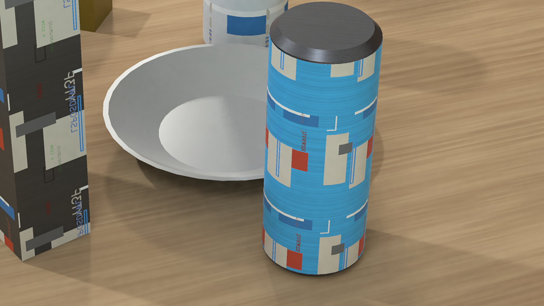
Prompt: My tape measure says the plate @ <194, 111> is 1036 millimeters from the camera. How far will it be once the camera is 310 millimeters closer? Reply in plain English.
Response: That would be 726 millimeters.

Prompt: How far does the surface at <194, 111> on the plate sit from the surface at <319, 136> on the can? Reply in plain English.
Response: I get 225 millimeters.

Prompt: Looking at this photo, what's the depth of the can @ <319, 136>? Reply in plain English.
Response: The depth is 828 millimeters.

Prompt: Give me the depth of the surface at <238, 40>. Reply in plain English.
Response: The depth is 1088 millimeters.

